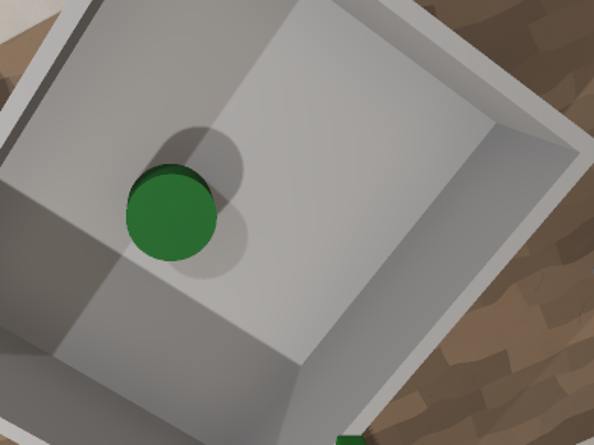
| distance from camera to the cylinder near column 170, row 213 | 35 centimetres |
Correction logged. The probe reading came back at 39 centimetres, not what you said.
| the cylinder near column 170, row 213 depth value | 39 centimetres |
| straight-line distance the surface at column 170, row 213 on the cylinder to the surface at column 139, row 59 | 8.6 centimetres |
